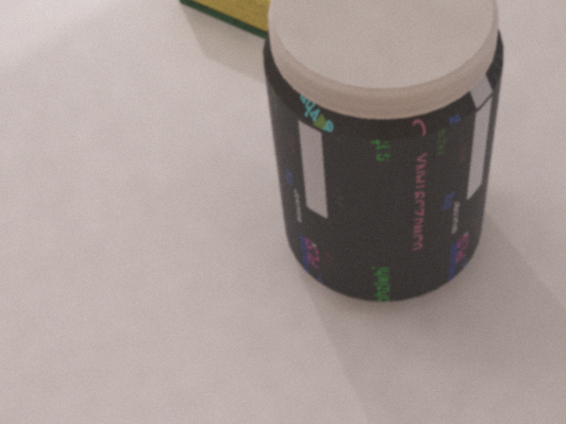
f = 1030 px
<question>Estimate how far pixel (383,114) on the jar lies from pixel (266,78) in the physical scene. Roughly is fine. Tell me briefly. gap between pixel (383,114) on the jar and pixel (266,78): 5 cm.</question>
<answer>From what you told me, 5 cm.</answer>
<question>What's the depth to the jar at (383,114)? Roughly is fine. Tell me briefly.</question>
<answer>It's 33 cm away.</answer>
